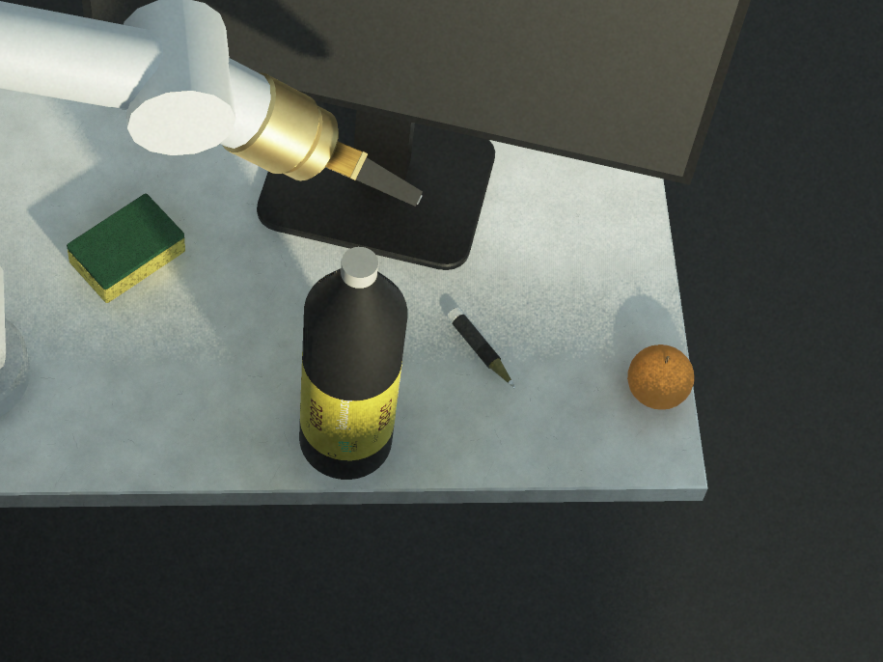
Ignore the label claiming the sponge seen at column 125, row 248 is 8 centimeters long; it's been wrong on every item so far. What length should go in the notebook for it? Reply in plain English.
11 centimeters.
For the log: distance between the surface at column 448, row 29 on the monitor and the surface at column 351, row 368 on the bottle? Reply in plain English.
~33 centimeters
